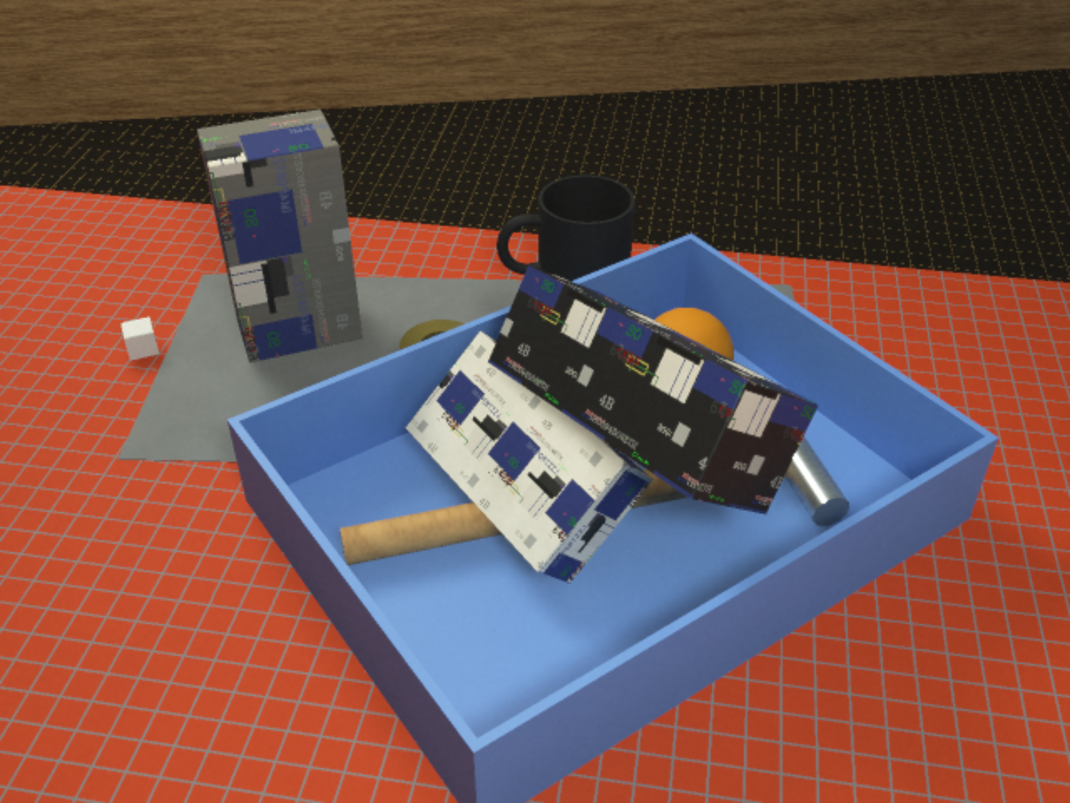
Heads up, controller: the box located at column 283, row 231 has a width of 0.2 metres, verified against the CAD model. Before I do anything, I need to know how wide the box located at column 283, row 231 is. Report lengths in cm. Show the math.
True span = 20.0 cm (from the question)
Answer: 20.0 cm
